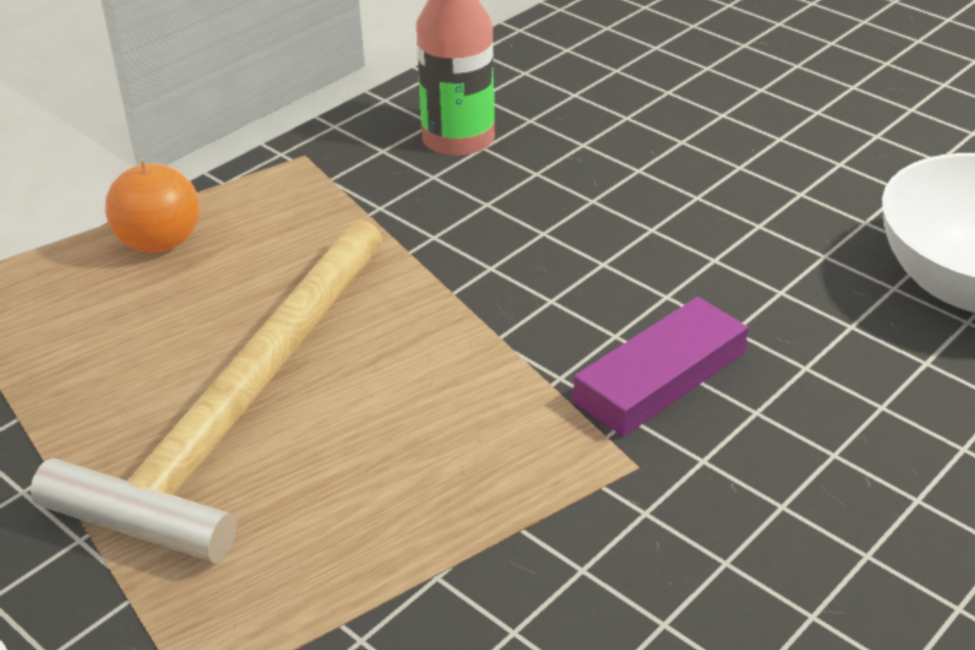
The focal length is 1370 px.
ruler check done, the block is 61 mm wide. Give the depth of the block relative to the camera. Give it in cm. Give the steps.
True size ≈ 6.1 cm (as stated)
Endpoints: (640, 333), (681, 396)
Apparent size = sqrt((681 - 640)^2 + (396 - 333)^2) = 75 px
Depth = focal length * true size / apparent size = 1370 * 6.1 / 75 = 111.4 cm
